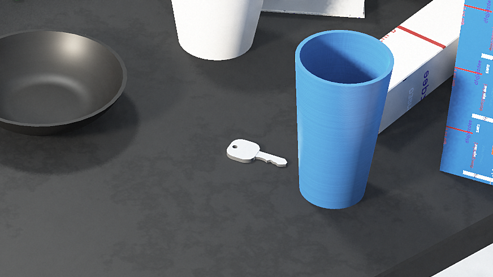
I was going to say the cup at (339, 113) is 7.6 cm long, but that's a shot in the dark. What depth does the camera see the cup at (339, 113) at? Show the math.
True size ≈ 12.5 cm
Edge pixels: (344, 30), (344, 207)
Size in pixels = 207 - 30 = 177 px
Focal length ≈ 1700 px
Distance = focal length * true size / size in pixels = 1700 * 12.5 / 177 = 120.1 cm
